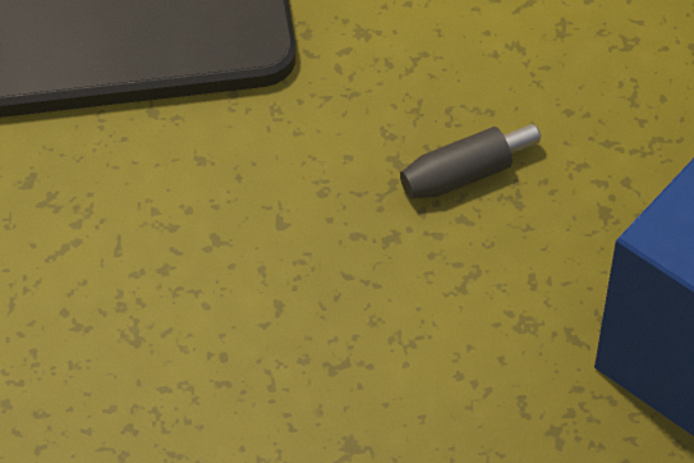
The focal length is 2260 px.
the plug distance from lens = 597 mm.
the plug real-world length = 40 mm.
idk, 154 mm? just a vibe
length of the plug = 40 mm.
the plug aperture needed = 12 mm.
